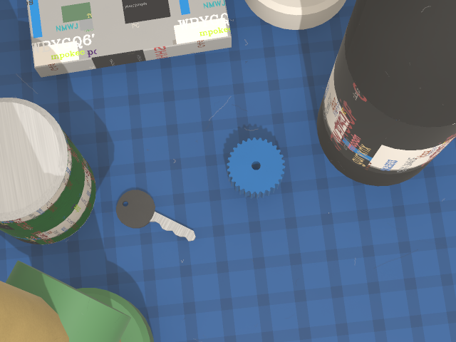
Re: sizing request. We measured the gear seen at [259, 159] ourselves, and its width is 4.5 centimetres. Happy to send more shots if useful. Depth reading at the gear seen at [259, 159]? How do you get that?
True size = 4.5 cm (given)
Edges: (227, 168), (284, 168)
Apparent size = 284 - 227 = 57 px
Focal length ≈ 830 px
Distance from the camera = focal length * true size / apparent size = 830 * 4.5 / 57 = 65.5 cm
